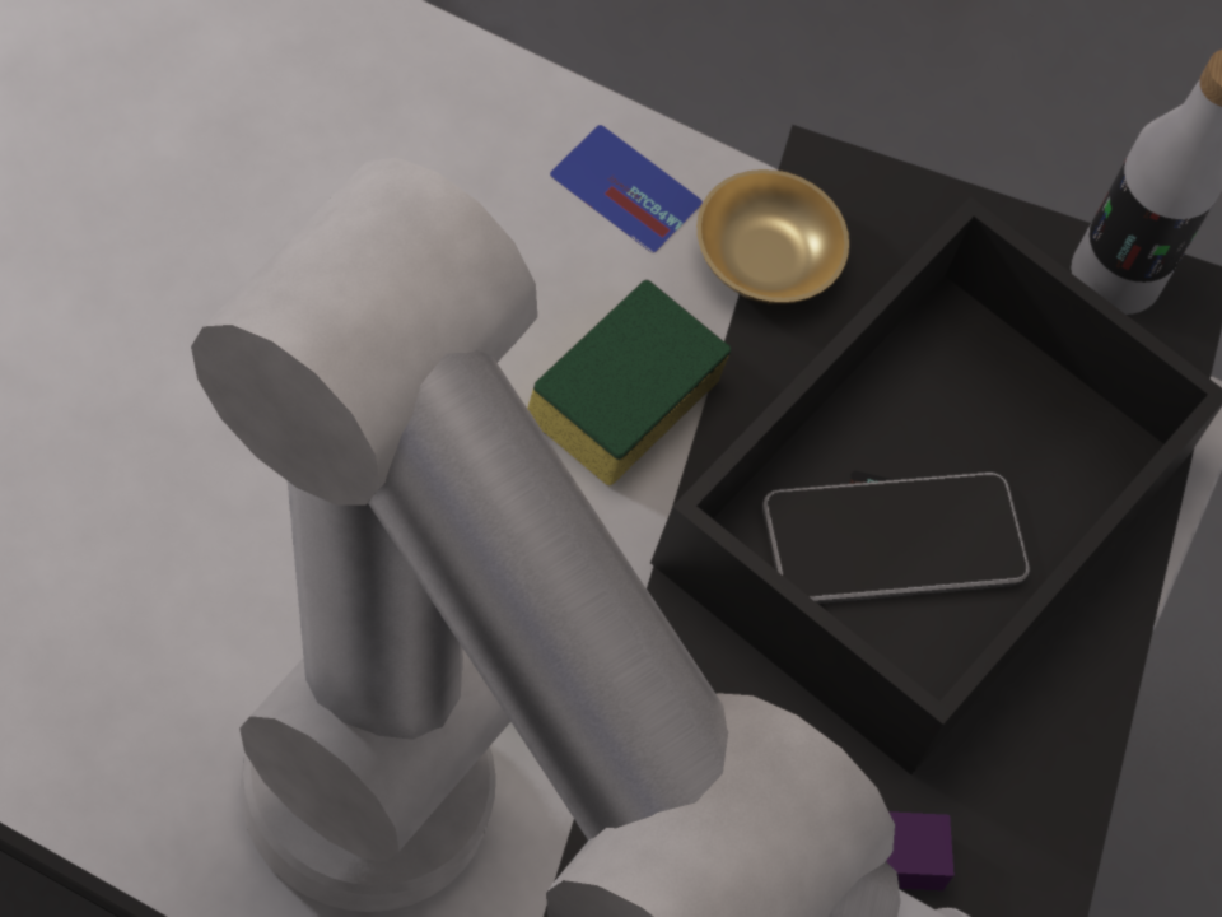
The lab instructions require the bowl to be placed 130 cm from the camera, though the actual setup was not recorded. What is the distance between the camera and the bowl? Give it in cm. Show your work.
Physical size ~ 9.5 cm
Opposite edges: (698, 236), (848, 236)
Apparent size = 848 - 698 = 150 px
Focal length ~ 3400 px
Distance from the camera = focal length * physical size / apparent size = 3400 * 9.5 / 150 = 215.3 cm
